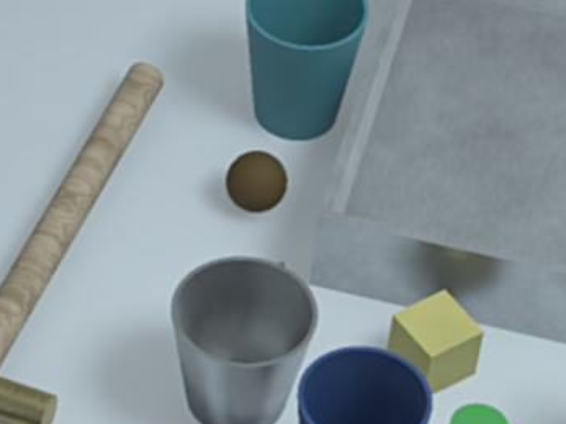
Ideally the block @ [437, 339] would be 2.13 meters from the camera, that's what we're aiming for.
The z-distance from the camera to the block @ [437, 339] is 1.52 meters.
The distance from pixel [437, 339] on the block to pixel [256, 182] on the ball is 0.17 meters.
